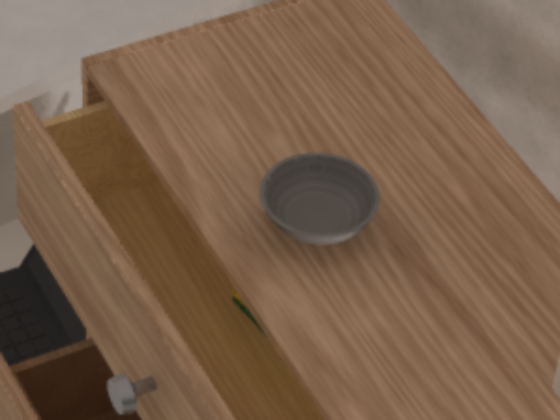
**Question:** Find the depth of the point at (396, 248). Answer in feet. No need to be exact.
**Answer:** 5 feet

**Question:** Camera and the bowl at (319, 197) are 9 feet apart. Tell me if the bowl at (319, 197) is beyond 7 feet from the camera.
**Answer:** Yes

